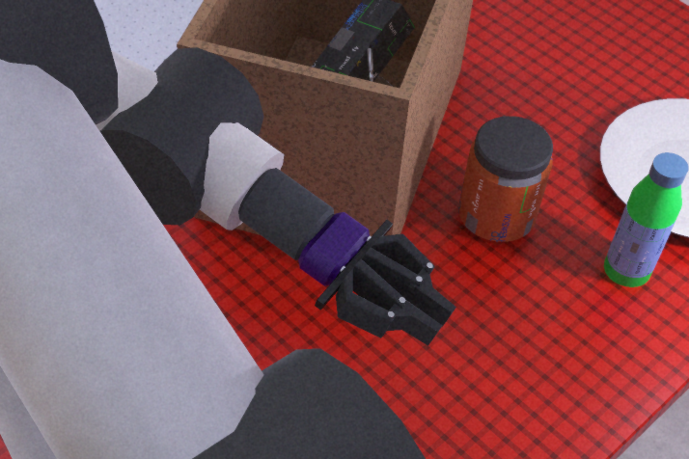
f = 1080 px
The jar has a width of 7.5 cm.
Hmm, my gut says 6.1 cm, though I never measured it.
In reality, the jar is 7.5 cm wide.
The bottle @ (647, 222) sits 95.4 cm from the camera.
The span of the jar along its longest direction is 12 cm.
